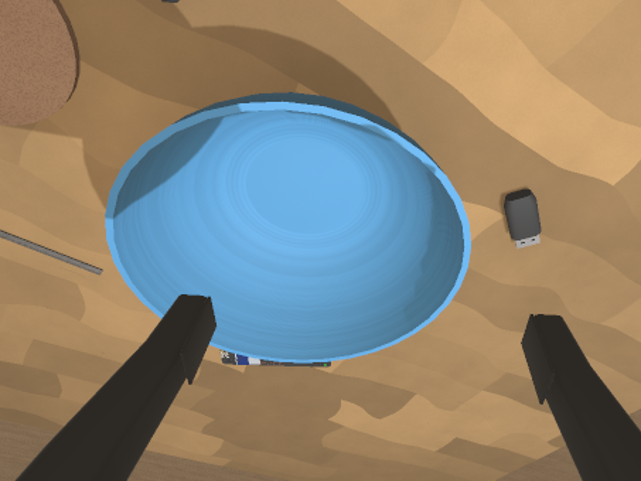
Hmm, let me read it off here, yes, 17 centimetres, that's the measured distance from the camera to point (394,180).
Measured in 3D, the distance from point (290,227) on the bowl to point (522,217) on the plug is 10 centimetres.
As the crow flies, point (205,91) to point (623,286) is 21.9 centimetres.
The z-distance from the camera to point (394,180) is 17 centimetres.
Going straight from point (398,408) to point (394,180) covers 19.8 centimetres.
